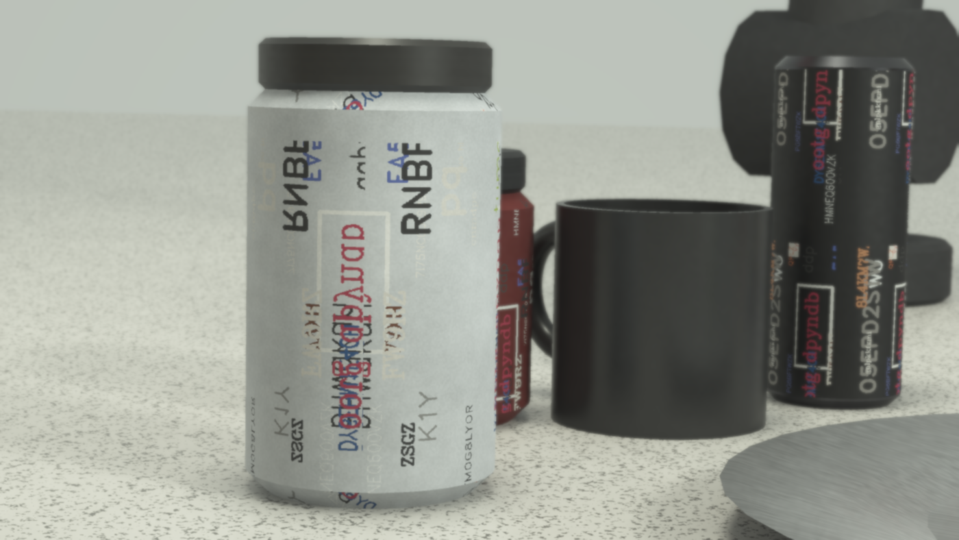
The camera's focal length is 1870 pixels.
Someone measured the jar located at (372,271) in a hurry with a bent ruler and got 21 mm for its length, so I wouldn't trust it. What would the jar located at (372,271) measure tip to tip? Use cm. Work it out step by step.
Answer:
Distance from the camera: about 52.6 cm
Opposite edges: (369, 508), (375, 38)
Span in the image = sqrt((375 - 369)^2 + (508 - 38)^2) = 470 px
Real span = distance from the camera * span in the image / focal length = 52.6 * 470 / 1870 = 13.2 cm
